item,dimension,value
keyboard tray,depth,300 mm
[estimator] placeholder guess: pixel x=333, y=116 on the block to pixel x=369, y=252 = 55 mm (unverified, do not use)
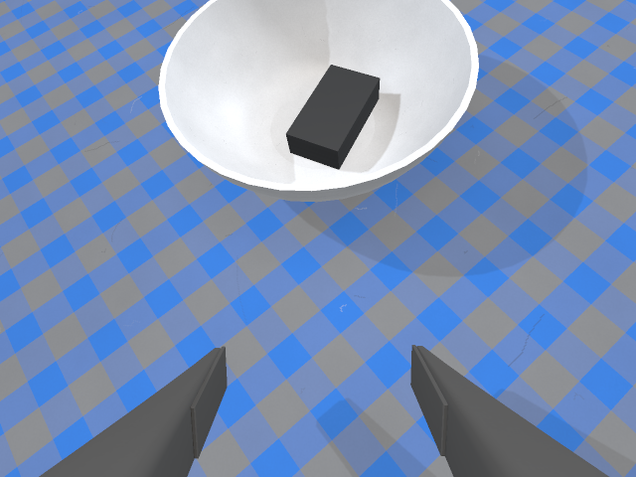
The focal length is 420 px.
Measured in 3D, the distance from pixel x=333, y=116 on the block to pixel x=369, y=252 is 71 mm.
